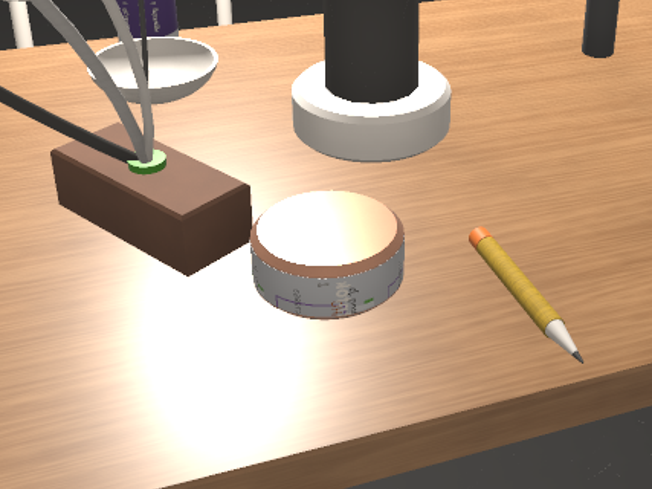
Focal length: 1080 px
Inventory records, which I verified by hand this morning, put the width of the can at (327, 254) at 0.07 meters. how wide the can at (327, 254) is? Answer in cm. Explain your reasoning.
Real span = 7.0 cm (your figure)
So the width is 7.0 cm.
